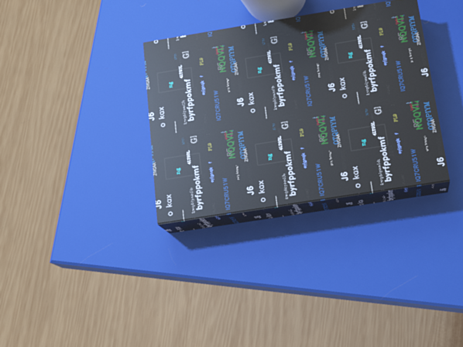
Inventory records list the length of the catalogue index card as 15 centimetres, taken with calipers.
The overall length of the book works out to 20.7 centimetres.
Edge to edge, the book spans 14.6 centimetres.
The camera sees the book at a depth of 62.8 centimetres.
